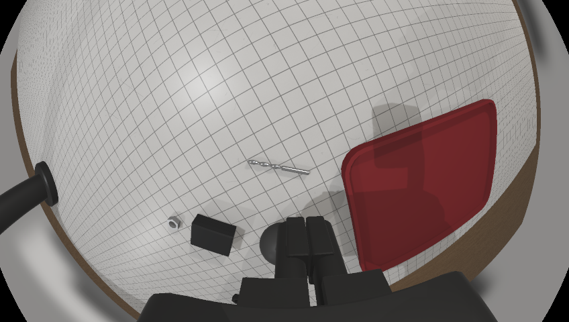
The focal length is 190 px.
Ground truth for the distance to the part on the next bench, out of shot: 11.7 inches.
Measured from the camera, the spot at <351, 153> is 5.7 inches away.
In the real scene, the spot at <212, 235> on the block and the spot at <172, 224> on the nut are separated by 2.2 inches, point to point.
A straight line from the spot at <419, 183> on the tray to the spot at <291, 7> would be 7.9 inches long.
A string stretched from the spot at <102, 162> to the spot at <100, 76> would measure 3.8 inches.
